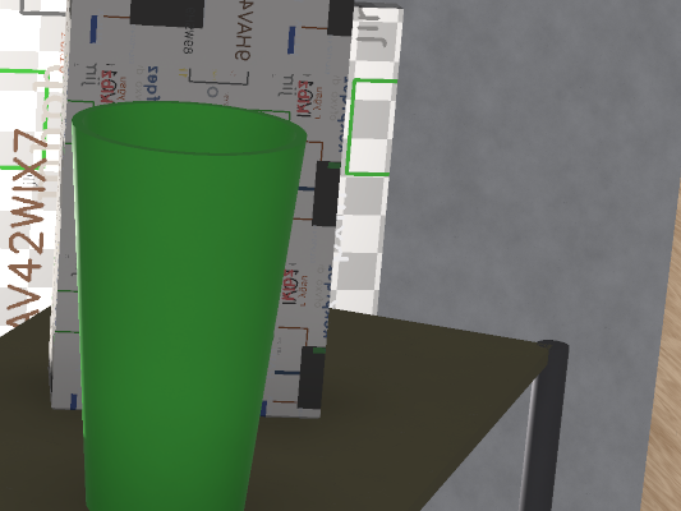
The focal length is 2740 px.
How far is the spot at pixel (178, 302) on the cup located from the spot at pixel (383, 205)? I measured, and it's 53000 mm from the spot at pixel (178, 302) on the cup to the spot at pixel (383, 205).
It looks closer to 1155 mm, so I'd double-check that 53000 mm.
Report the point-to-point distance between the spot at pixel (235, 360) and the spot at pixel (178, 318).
around 22 mm
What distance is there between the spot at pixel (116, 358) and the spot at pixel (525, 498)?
around 272 mm
